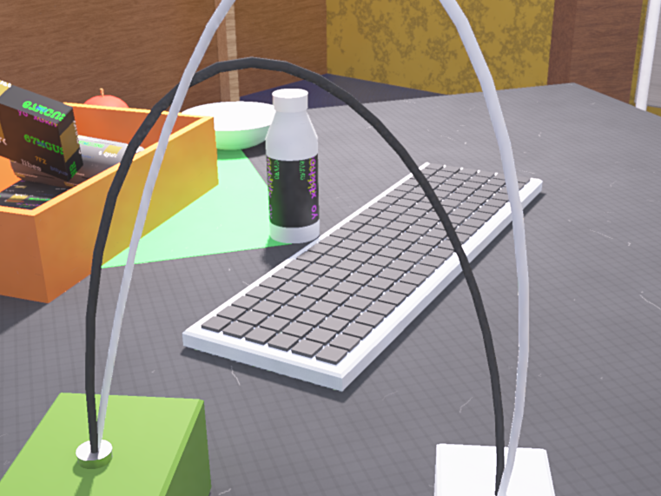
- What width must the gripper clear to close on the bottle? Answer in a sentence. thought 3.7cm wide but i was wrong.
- Edge to edge, the bottle spans 4.5cm.
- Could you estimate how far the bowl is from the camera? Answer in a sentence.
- In camera coordinates, the bowl has a depth of 114.4cm.
